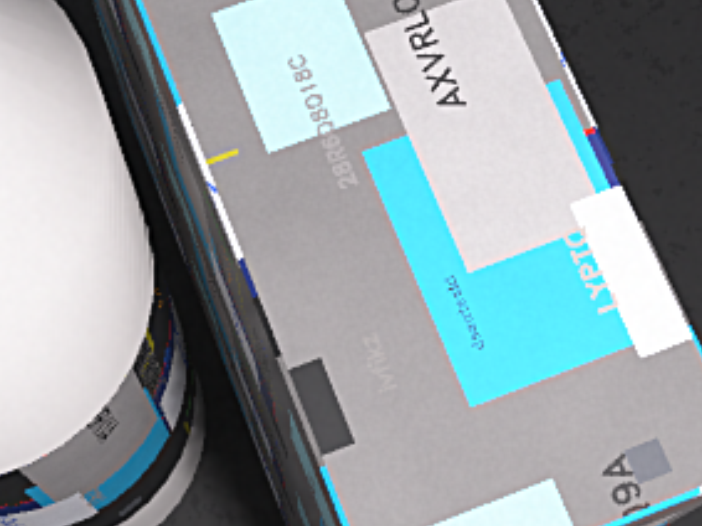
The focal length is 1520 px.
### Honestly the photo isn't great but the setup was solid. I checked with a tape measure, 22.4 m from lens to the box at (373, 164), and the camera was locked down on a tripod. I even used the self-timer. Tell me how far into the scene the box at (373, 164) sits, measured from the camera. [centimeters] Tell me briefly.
22.4 m can't be right. It looks like about 22.4 cm.

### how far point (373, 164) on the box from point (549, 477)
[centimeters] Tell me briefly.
Close to 5.2 cm.

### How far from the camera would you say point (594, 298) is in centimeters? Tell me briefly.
Somewhere near 21.8 cm.

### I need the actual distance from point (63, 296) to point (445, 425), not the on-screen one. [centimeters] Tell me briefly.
I get 7.5 cm.

